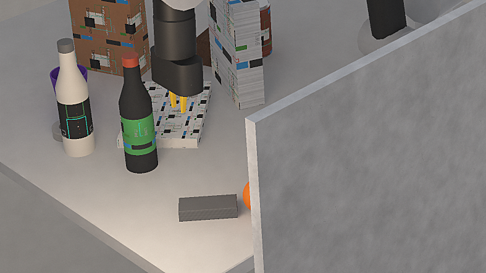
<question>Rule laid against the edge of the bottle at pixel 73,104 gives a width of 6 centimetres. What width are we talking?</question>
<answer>6 centimetres</answer>
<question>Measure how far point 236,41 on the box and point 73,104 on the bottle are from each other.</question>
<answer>around 35 centimetres</answer>
